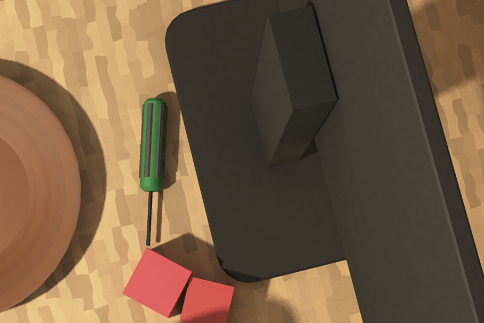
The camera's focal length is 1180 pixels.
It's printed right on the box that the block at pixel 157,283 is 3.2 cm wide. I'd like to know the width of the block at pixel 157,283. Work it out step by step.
Physical size = 3.2 cm (given)
There's nothing to calculate: the width is 3.2 cm.
